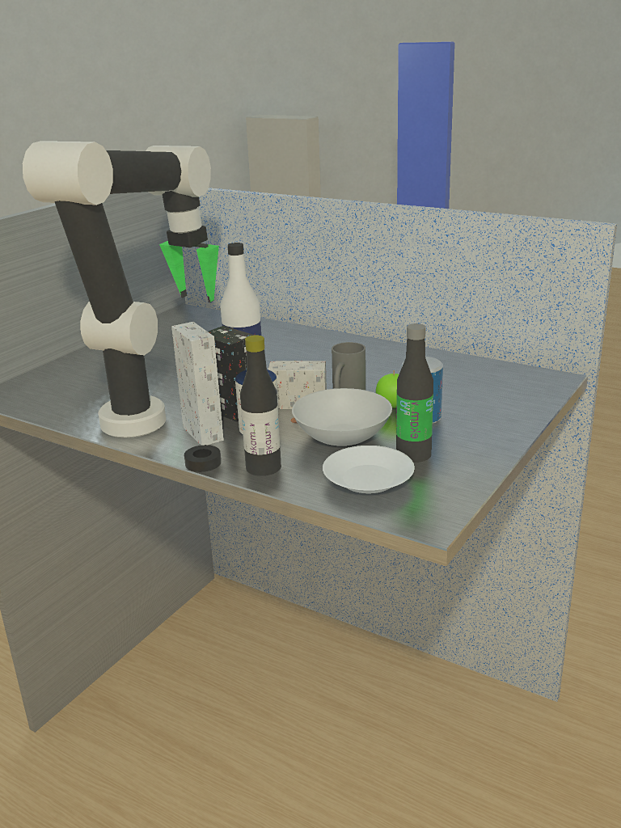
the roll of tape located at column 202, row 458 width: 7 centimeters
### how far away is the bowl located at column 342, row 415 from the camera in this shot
180 centimeters

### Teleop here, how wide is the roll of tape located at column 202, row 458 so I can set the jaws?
7 centimeters

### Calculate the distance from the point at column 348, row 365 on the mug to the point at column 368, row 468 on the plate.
31 centimeters

